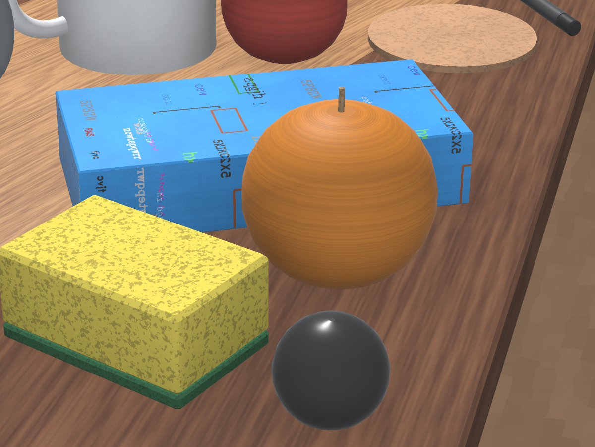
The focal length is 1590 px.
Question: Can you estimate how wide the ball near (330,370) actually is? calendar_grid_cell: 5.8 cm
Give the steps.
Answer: Depth ≈ 56.6 cm
Endpoints: (271, 370), (389, 370)
Size in the image = 389 − 271 = 118 px
Physical size = depth × size in the image ÷ focal length = 56.6 × 118 ÷ 1590 = 4.2 cm
